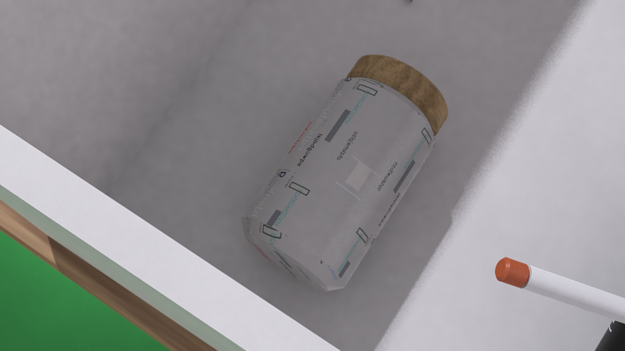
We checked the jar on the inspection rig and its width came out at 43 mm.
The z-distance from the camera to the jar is 267 mm.
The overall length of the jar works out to 88 mm.
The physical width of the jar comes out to 43 mm.
